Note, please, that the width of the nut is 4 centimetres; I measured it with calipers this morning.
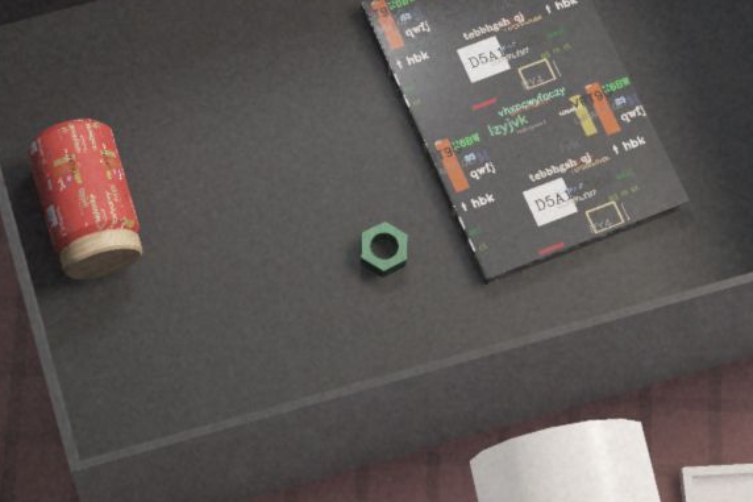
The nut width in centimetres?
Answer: 4 centimetres.
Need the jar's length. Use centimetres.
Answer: 14 centimetres.
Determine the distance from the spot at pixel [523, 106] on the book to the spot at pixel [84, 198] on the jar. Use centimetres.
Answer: 41 centimetres.
